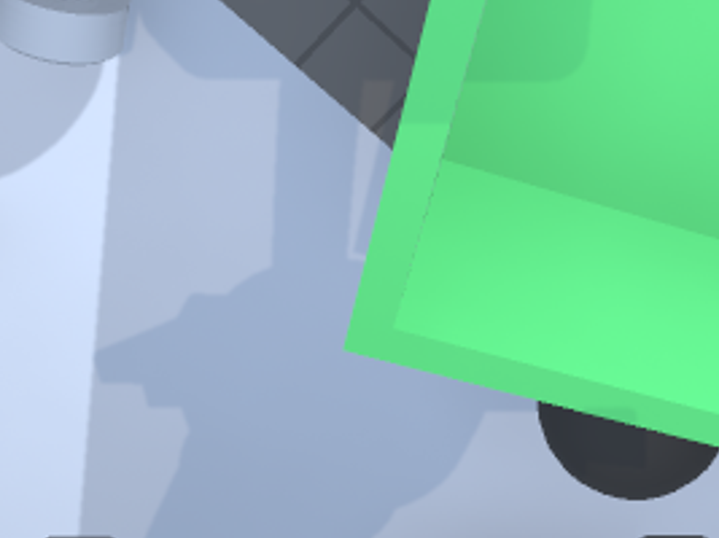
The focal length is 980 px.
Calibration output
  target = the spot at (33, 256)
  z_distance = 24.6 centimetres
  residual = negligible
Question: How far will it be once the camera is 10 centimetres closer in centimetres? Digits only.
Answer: 14.6

